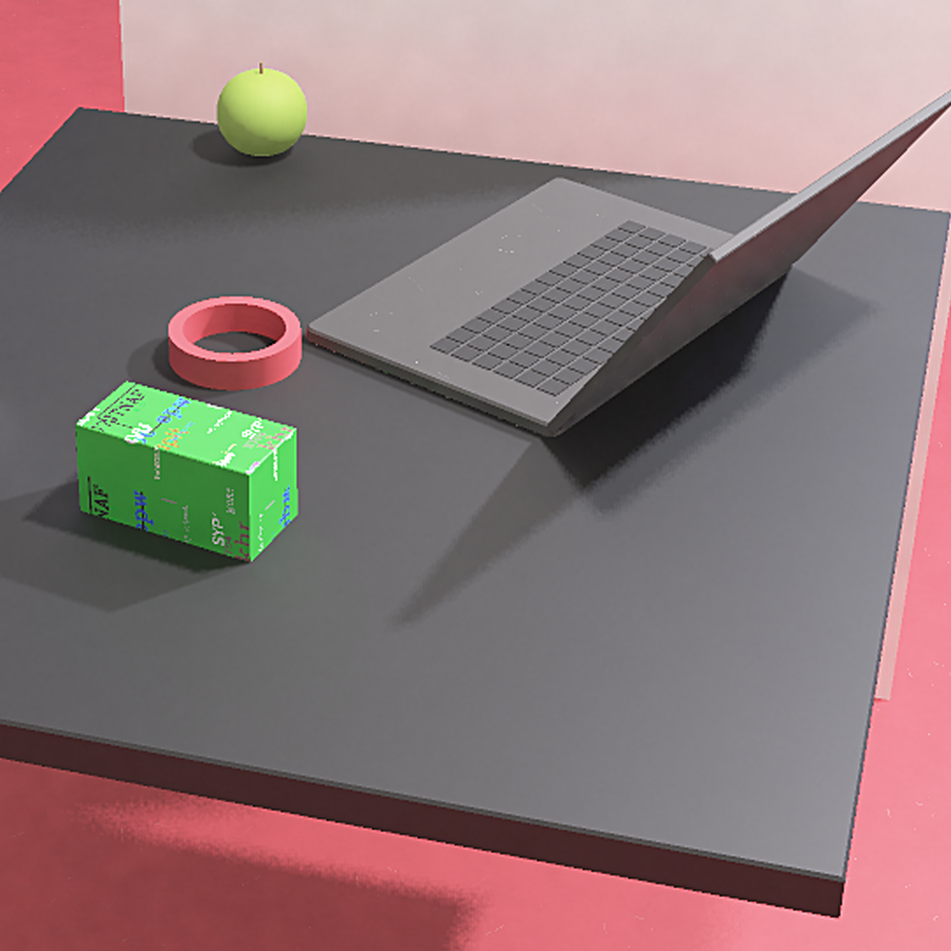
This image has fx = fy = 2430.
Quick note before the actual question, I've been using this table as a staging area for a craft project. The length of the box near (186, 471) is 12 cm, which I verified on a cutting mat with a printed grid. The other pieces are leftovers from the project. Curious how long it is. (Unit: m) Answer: 0.12 m
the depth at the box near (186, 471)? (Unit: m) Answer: roughly 1.25 m
